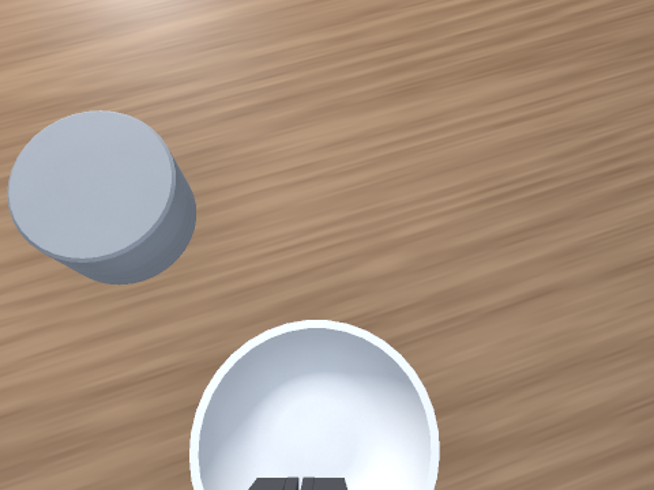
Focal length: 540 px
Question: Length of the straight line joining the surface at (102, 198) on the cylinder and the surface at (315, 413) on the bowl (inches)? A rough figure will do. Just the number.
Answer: 4

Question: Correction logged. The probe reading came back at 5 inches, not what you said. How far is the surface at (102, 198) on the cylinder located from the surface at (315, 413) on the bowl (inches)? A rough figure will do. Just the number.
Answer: 5

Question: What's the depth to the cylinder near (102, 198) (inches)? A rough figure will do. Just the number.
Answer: 9

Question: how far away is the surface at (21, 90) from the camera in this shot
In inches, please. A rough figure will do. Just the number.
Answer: 11

